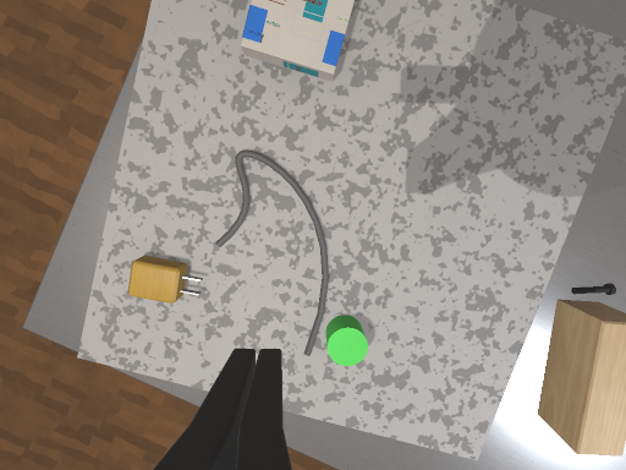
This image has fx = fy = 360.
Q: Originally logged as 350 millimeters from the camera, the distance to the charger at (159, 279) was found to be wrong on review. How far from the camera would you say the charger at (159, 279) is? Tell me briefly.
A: 302 millimeters.
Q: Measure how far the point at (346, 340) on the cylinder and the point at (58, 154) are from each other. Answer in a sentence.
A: It comes to 1085 millimeters.
